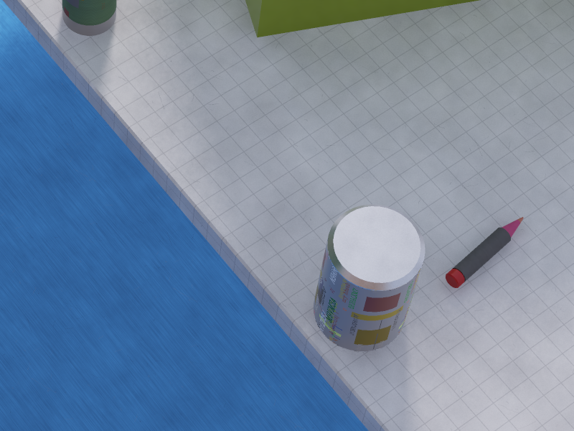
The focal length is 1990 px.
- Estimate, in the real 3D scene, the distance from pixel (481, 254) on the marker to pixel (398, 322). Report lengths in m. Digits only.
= 0.11
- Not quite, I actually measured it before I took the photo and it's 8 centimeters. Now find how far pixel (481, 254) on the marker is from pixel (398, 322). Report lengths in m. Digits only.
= 0.08
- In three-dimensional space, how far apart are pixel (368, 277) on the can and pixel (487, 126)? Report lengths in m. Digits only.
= 0.2
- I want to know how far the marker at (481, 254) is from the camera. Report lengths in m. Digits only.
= 1.2
